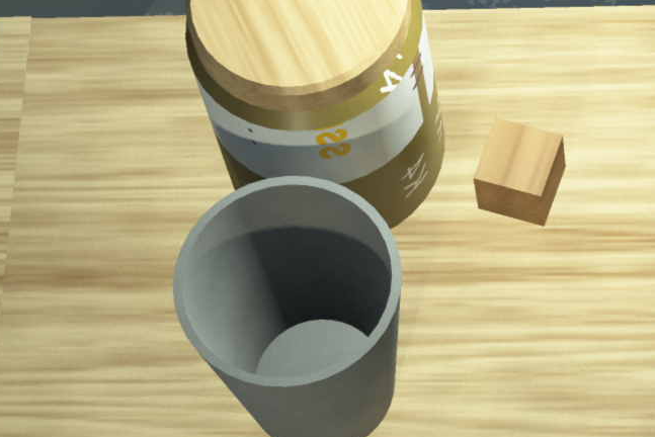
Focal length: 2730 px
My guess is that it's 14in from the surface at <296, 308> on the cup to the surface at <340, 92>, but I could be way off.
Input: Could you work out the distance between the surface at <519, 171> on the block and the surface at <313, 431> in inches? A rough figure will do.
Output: 5in
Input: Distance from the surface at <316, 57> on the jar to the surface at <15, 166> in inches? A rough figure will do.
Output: 7in
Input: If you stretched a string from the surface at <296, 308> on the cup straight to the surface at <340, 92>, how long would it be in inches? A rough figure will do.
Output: 4in
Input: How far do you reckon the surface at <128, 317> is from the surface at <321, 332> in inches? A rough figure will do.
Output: 3in
